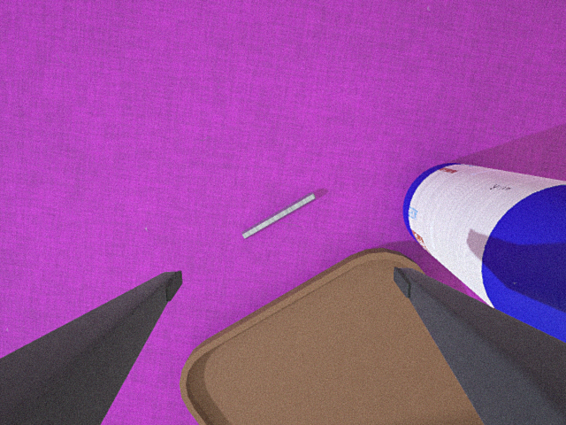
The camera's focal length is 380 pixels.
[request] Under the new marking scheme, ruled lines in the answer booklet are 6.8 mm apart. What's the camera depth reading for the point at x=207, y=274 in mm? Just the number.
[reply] 277
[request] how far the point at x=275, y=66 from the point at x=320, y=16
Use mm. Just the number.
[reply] 41
